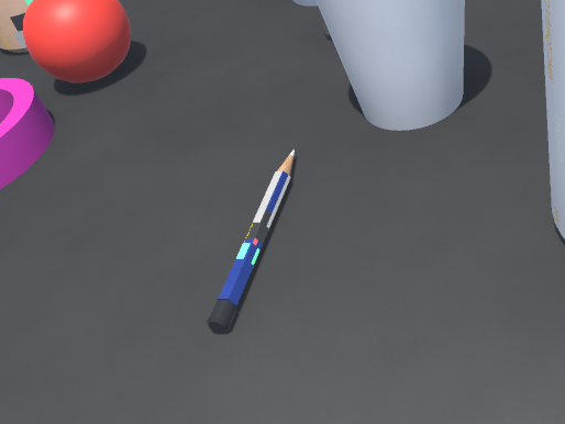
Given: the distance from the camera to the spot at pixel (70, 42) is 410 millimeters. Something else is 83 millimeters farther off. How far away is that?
493 millimeters
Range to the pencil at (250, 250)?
271 millimeters
